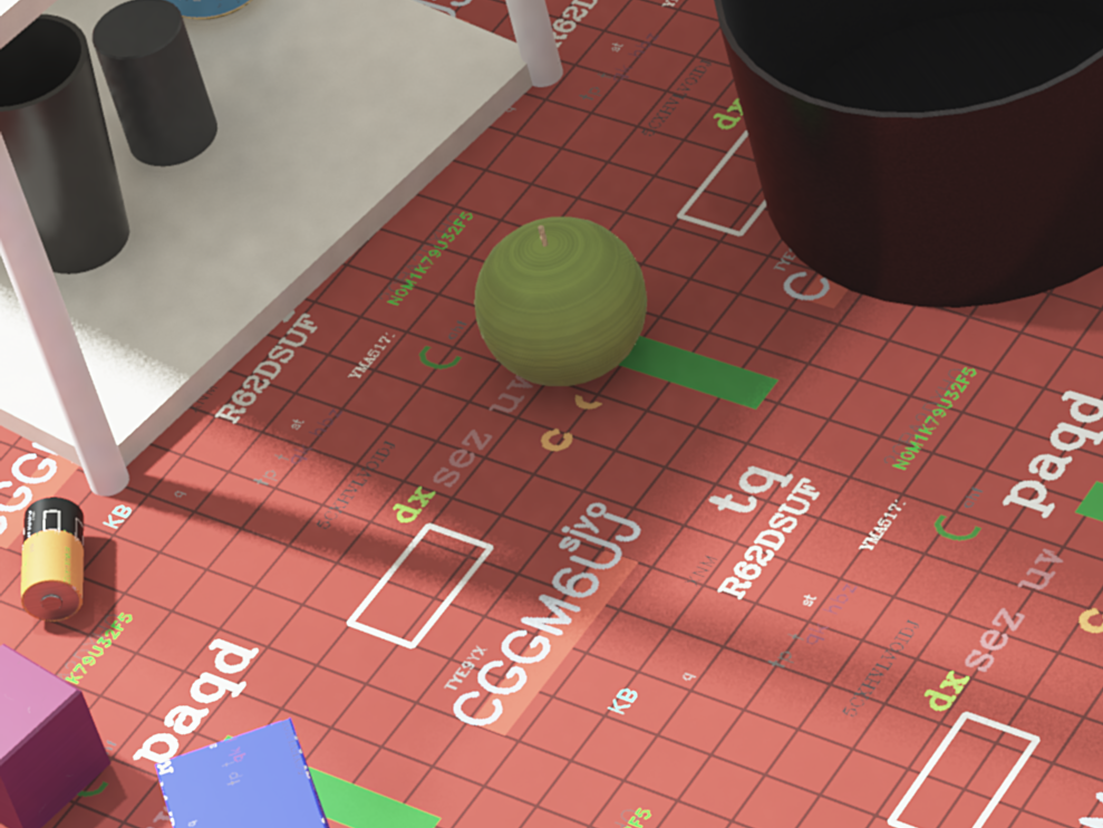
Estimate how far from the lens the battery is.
6.5 ft, roughly.

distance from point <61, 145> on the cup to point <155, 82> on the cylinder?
Approximately 0.3 ft.

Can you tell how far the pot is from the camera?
That's 7 ft.

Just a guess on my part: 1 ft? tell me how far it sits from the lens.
The camera is 7 ft from the pot.

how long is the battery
It measures roughly 0.2 ft.

